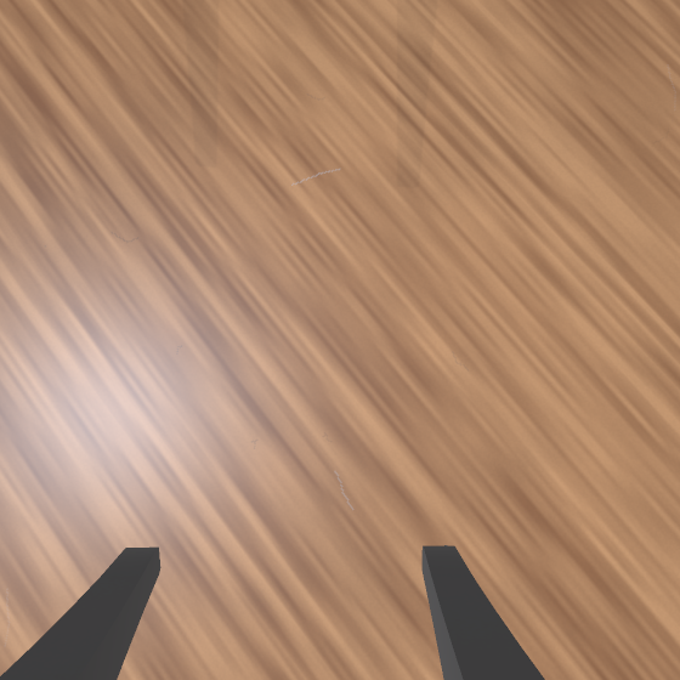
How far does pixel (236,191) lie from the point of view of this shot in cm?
20.6 cm
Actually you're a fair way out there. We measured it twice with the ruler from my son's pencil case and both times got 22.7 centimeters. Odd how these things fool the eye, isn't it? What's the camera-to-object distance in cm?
22.7 cm
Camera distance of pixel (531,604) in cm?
19.7 cm
